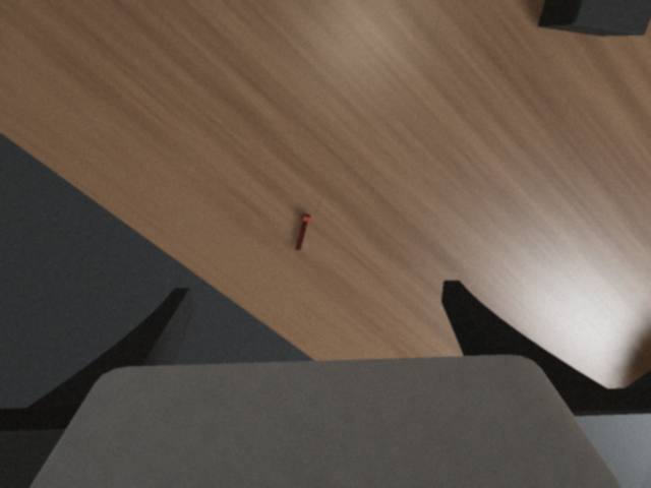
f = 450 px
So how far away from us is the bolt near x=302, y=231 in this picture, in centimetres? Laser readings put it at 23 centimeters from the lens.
23 centimeters
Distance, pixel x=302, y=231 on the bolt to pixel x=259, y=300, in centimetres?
around 5 centimeters
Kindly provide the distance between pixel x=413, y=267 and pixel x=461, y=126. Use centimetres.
around 7.8 centimeters
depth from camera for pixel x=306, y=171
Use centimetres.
around 22.1 centimeters
